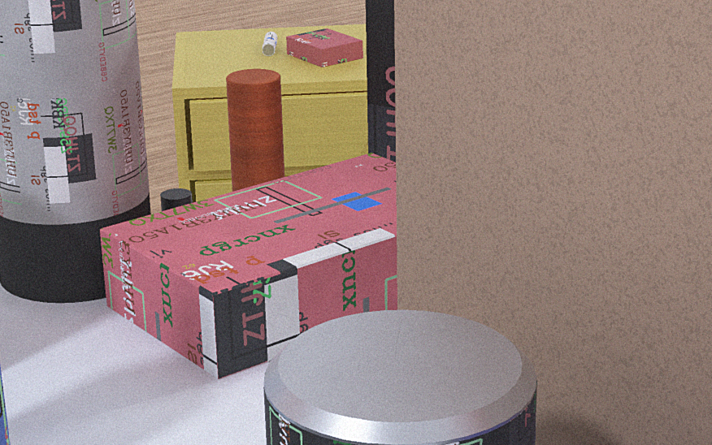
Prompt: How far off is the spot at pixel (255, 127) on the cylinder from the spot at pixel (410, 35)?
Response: approx. 0.286 m

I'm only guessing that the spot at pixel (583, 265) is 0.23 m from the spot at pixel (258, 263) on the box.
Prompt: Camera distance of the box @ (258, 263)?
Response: approx. 0.647 m

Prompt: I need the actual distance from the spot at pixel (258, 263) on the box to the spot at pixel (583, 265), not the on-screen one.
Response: approx. 0.222 m

